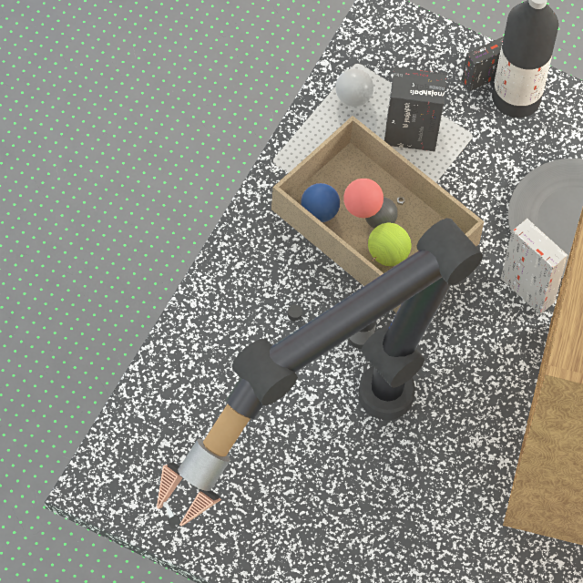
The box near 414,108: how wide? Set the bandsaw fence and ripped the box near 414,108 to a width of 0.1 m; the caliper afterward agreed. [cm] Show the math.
Actual size = 10.0 cm (from the question)
No estimate is needed, so the answer is 10.0 cm.
